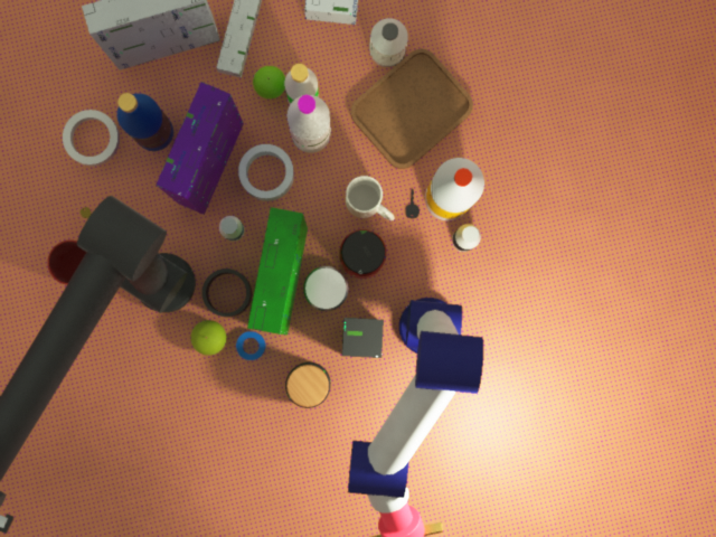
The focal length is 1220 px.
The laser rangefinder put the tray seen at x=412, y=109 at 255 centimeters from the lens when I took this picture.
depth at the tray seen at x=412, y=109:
255 centimeters
